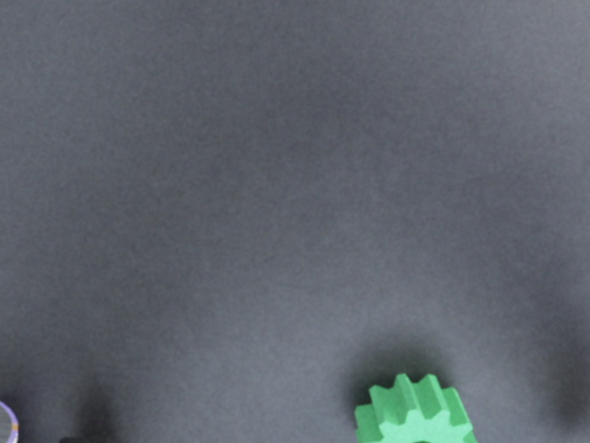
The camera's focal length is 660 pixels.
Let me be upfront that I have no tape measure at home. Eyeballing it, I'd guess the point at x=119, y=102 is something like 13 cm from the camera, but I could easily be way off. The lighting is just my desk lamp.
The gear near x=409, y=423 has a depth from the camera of 13.5 cm.
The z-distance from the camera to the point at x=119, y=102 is 11.4 cm.
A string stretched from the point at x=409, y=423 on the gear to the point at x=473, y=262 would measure 3.5 cm.
